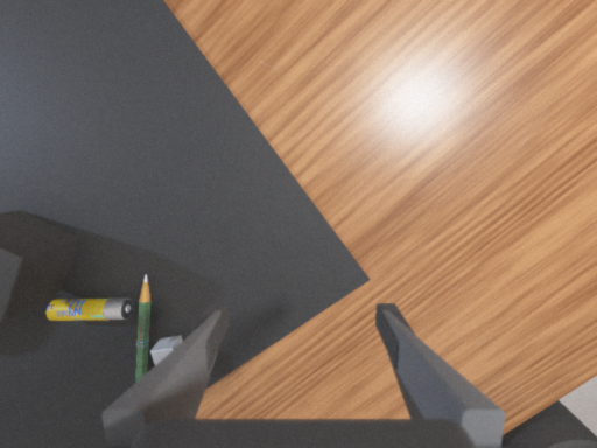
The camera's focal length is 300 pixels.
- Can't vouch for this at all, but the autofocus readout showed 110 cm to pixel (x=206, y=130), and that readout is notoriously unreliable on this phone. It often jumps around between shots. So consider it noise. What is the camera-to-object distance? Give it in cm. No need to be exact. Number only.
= 24
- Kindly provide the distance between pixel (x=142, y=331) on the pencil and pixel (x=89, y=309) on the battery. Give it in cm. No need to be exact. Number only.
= 5
